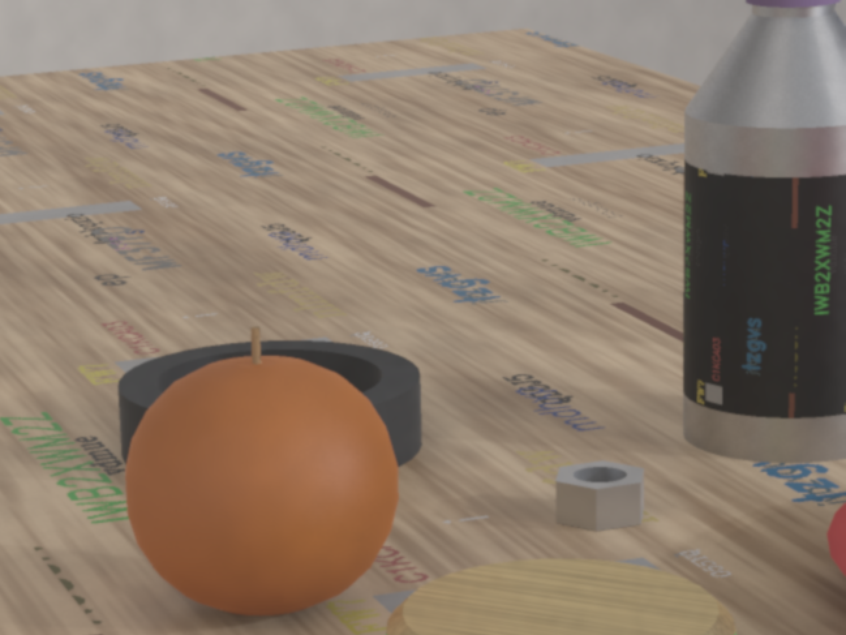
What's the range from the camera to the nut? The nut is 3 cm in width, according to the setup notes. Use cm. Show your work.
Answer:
Real size ≈ 3.0 cm (as stated)
Opposite edges: (555, 496), (643, 496)
Apparent size = 643 - 555 = 88 px
Focal length ≈ 2930 px
Distance = focal length · real size / apparent size = 2930 · 3.0 / 88 = 99.9 cm
